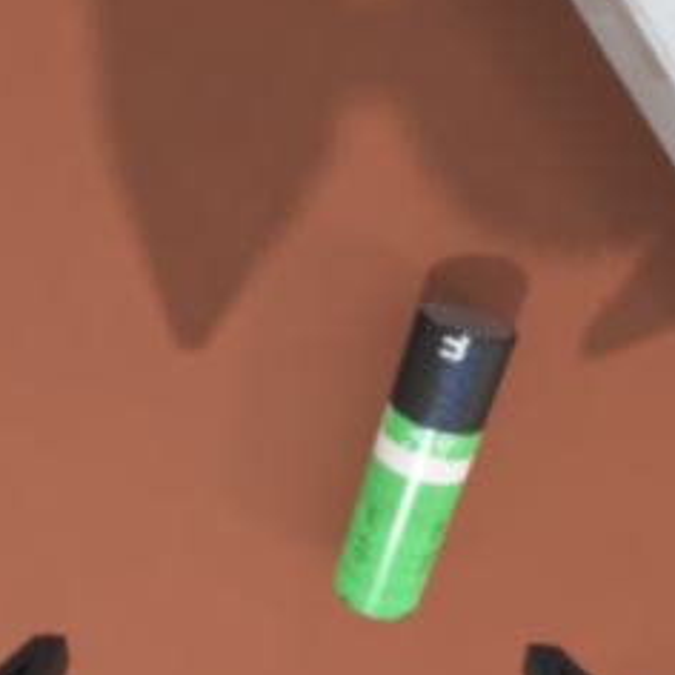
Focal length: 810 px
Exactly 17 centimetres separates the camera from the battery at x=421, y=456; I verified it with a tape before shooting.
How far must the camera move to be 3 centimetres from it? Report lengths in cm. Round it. 14 centimetres
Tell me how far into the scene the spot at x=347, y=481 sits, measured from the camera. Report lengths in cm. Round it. about 20 centimetres
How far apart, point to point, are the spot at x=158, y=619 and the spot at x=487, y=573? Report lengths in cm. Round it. about 9 centimetres
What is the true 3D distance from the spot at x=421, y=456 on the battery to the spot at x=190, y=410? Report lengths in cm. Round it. about 6 centimetres
